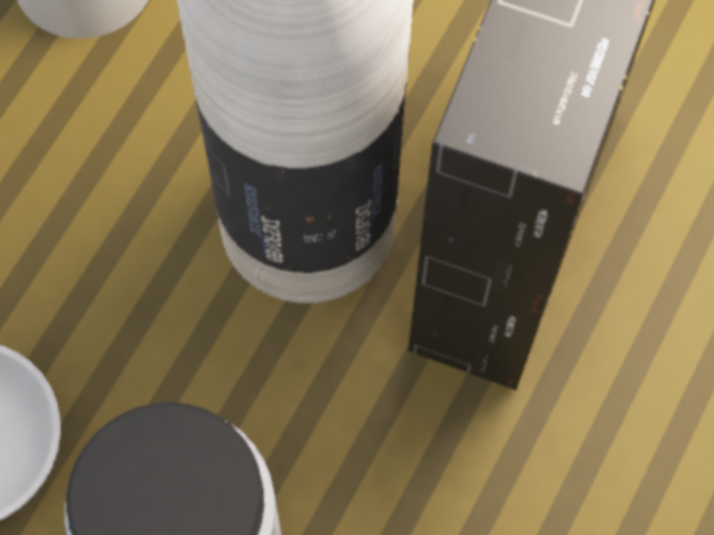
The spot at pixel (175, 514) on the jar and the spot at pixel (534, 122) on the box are 20.9cm apart.
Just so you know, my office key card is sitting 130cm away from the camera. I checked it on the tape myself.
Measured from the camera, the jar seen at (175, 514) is 61.1cm away.
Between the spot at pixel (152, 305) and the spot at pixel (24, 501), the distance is 11.8cm.
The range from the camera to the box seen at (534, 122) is 54.9cm.
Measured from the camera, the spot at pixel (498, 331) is 68.7cm away.
